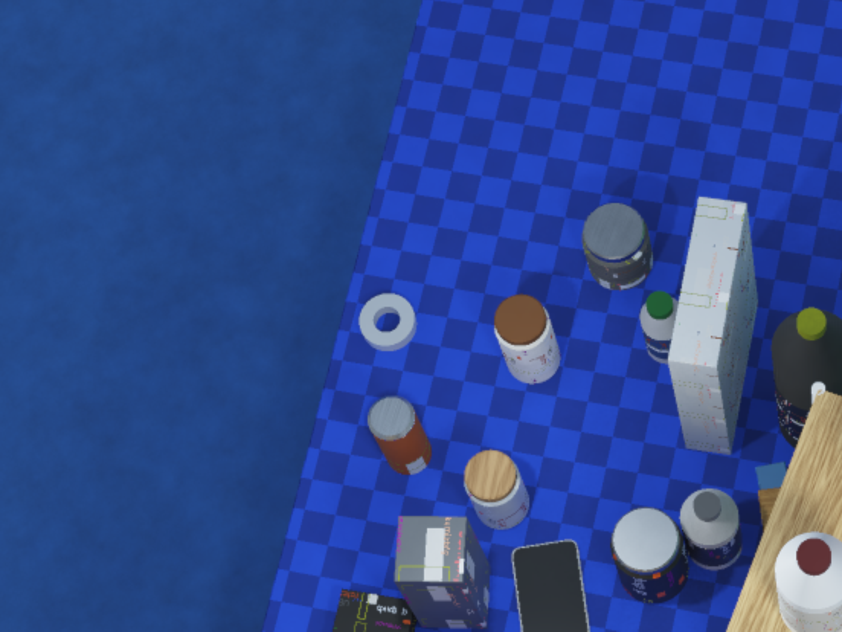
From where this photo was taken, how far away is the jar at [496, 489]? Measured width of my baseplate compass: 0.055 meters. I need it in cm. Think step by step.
Physical size ≈ 6.0 cm
Edges: (470, 500), (521, 479)
Apparent size = √((521 − 470)² + (500 − 479)²) = 55 px
Focal length ≈ 2730 px
Distance from the camera = focal length × physical size / apparent size = 2730 × 6.0 / 55 = 297.8 cm
